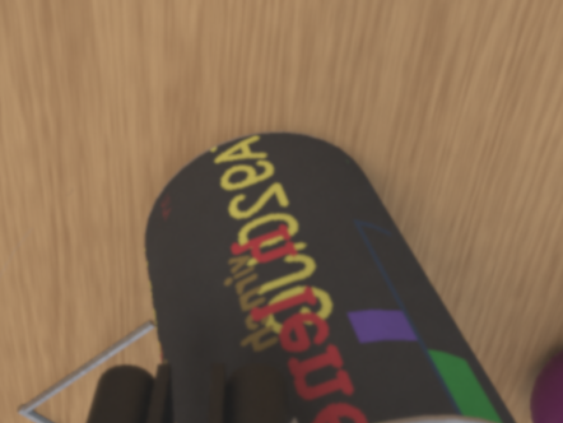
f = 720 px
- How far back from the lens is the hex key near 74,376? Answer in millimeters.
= 248
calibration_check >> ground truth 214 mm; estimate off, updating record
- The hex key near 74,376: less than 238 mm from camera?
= Yes
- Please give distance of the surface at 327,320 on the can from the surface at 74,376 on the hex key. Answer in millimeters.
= 115
